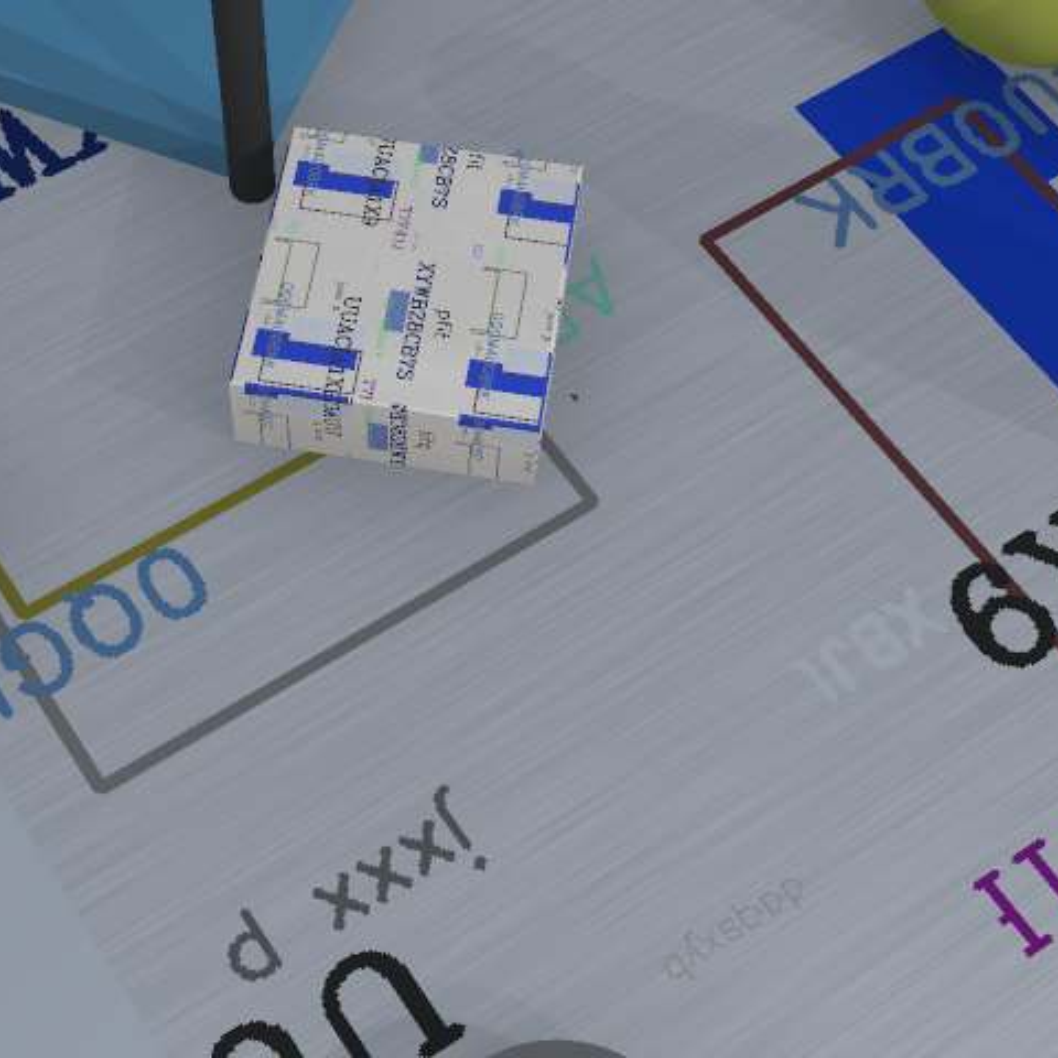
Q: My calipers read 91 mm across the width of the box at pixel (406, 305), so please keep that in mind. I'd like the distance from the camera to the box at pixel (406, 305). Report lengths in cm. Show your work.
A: True size ≈ 9.1 cm (your figure)
Edges: (253, 280), (559, 325)
Size in pixels = √((559 − 253)² + (325 − 280)²) = 309 px
Focal length ≈ 2170 px
Distance from the camera = focal length × true size / size in pixels = 2170 × 9.1 / 309 = 63.9 cm
